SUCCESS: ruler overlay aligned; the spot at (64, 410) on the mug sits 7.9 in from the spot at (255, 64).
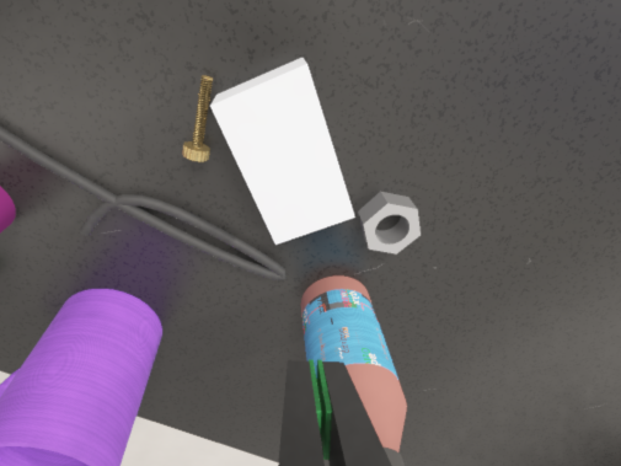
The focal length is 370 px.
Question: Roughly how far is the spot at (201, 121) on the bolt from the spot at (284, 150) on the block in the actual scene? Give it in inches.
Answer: Straight line: 1.9 in.

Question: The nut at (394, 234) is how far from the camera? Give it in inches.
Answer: Depth: 9.5 in.

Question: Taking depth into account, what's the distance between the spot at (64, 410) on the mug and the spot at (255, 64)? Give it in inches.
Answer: 7.9 in

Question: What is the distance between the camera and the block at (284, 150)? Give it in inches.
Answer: It's 7.4 in away.

